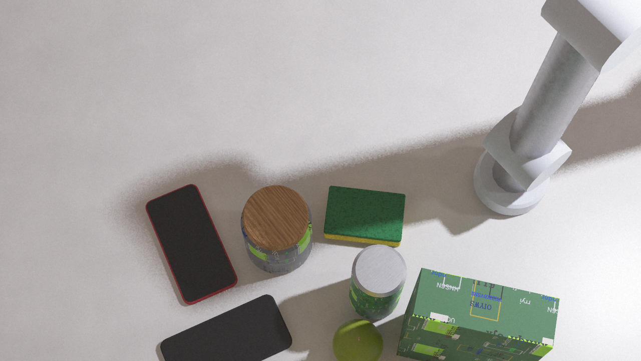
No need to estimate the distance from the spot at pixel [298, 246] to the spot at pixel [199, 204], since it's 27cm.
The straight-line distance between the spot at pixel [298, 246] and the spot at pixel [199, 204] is 27cm.
